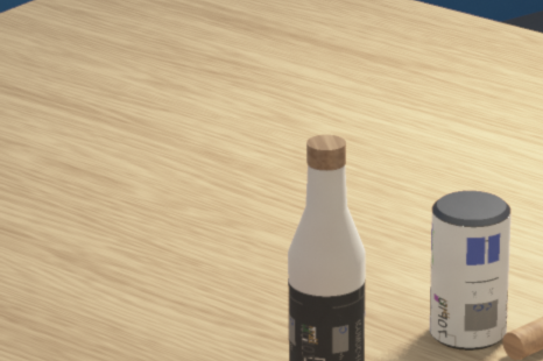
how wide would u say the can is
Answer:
Roughly 0.06 meters
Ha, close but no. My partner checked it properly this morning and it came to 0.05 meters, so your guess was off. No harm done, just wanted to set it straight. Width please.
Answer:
0.05 meters
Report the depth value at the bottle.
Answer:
Roughly 1.37 meters
